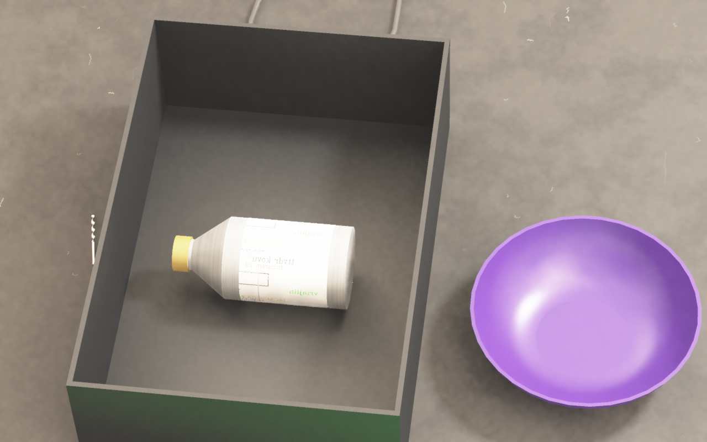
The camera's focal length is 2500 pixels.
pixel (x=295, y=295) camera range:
6.8 ft.
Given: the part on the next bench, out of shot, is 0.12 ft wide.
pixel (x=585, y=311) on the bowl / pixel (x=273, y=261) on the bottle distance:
0.9 ft.
